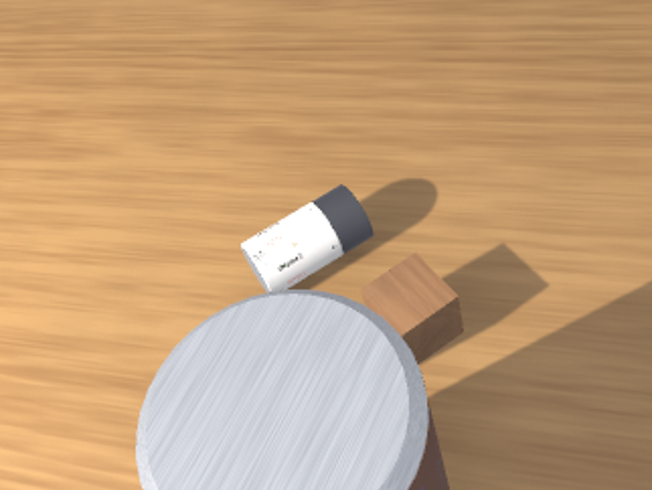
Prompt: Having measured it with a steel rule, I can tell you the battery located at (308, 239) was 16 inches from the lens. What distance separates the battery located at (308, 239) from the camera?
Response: 16 inches

